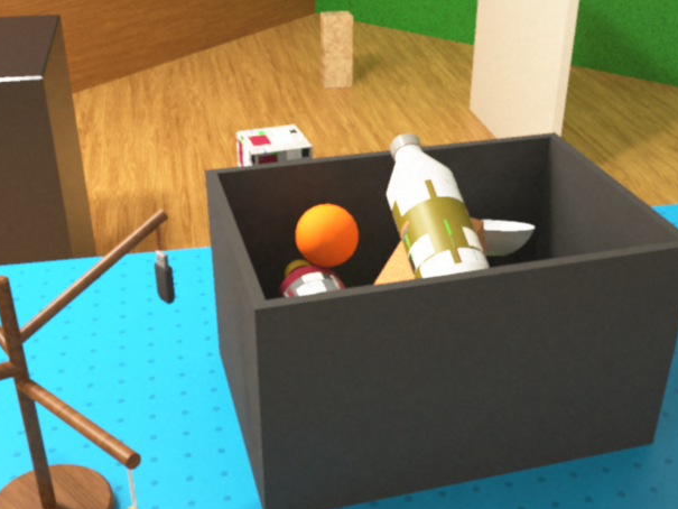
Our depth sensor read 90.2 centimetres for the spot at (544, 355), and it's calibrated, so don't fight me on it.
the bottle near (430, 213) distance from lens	91.3 centimetres
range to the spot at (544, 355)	90.2 centimetres
